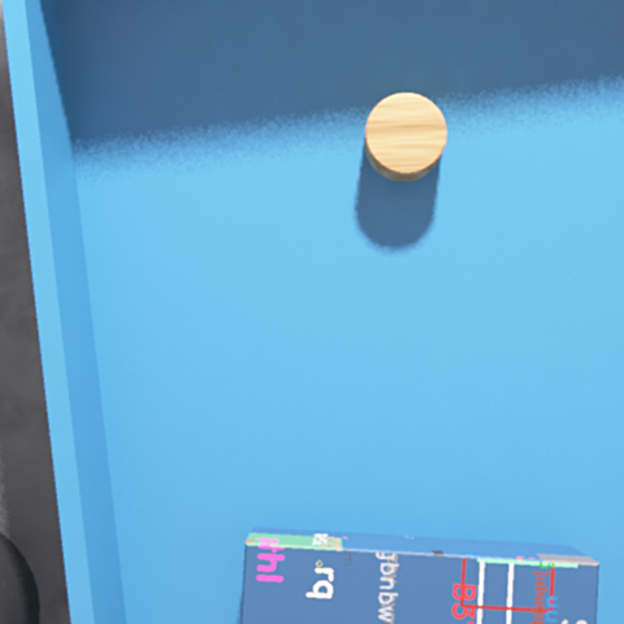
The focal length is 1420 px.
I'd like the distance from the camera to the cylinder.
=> 0.562 metres.
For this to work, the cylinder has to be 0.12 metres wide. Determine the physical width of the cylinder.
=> 0.032 metres.
